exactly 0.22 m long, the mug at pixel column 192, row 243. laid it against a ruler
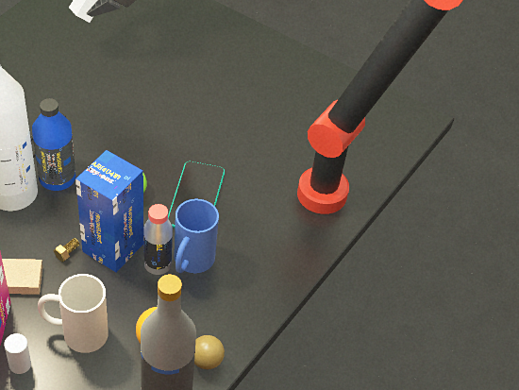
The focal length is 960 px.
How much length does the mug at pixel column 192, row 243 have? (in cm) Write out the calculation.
True size ≈ 22.0 cm, as given
No estimate is needed, so the answer is 22.0 cm.
